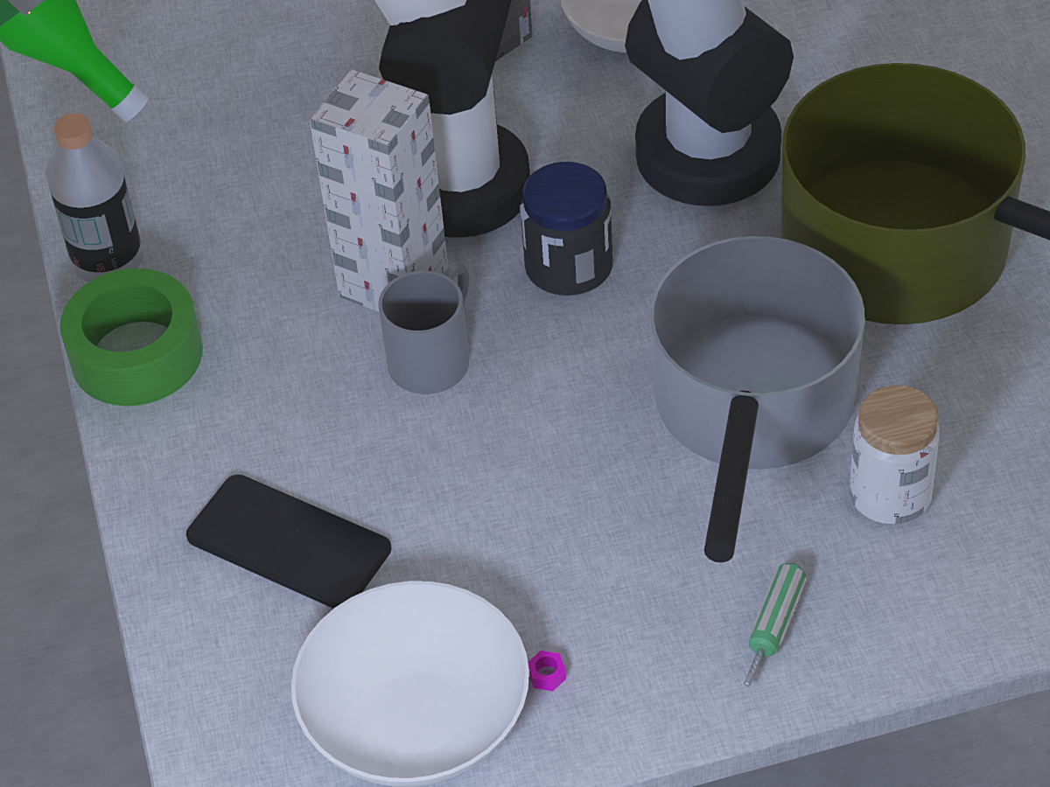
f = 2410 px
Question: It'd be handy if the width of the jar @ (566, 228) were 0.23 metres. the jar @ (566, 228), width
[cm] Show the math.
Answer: Depth ≈ 202.0 cm
Edge pixels: (522, 230), (611, 226)
Size in pixels = √((611 − 522)² + (230 − 226)²) = 89 px
Physical size = depth × size in pixels / focal length = 202.0 × 89 / 2410 = 7.5 cm
